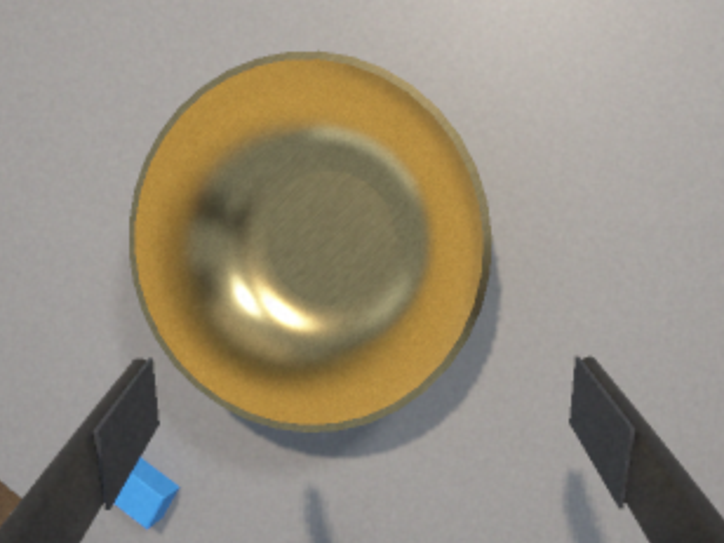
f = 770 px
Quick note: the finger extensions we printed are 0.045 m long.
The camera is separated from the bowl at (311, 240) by 0.316 m.
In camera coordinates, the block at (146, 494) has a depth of 0.332 m.
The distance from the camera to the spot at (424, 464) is 0.317 m.
